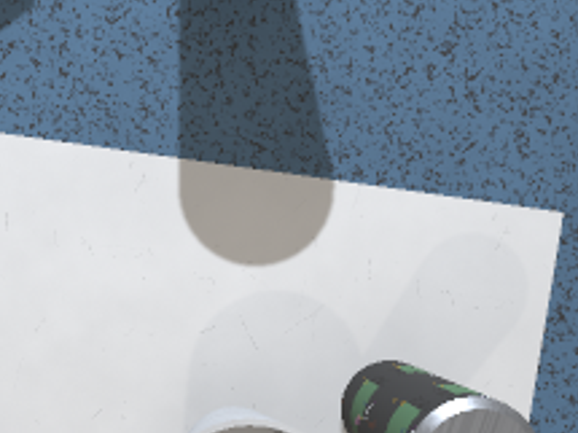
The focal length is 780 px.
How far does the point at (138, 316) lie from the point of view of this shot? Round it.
About 0.42 m.

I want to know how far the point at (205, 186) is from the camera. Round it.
About 0.43 m.

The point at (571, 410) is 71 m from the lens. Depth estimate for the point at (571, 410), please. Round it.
About 0.45 m, going by the photo. Is 71 m a typo?

